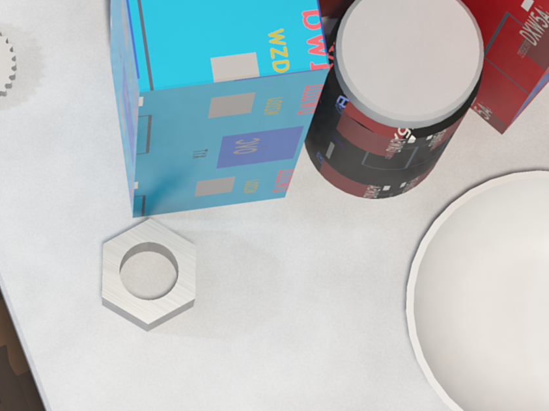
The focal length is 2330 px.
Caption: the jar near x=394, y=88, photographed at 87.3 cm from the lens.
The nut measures 3.8 cm across.
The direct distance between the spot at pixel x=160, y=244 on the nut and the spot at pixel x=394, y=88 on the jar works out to 14.6 cm.
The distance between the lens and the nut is 96.7 cm.
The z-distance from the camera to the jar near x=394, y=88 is 87.3 cm.
